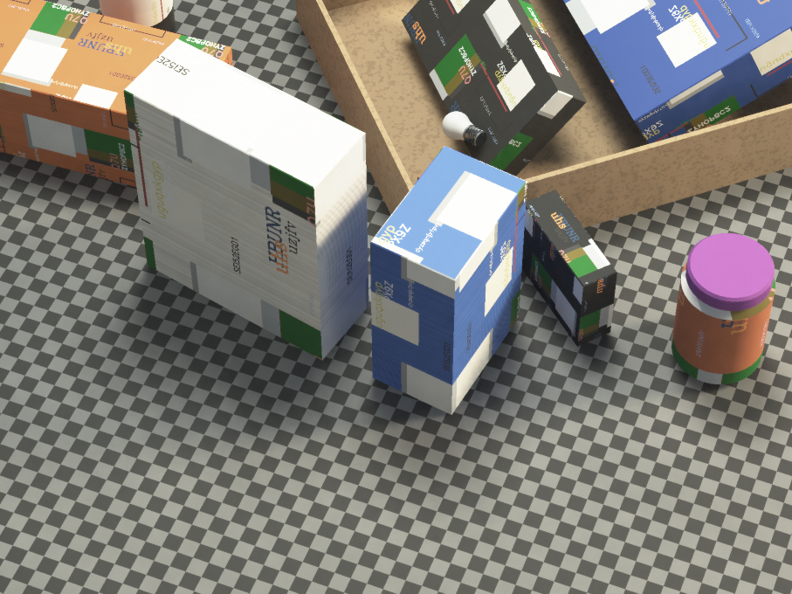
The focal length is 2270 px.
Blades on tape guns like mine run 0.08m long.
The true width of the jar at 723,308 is 0.07m.
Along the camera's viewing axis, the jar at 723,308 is 1.64m out.
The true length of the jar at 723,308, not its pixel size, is 0.12m.
